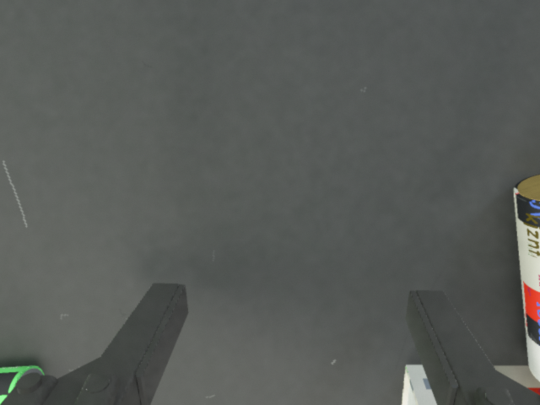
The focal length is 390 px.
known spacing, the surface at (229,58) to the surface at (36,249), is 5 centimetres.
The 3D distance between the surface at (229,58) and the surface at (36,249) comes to 5 centimetres.
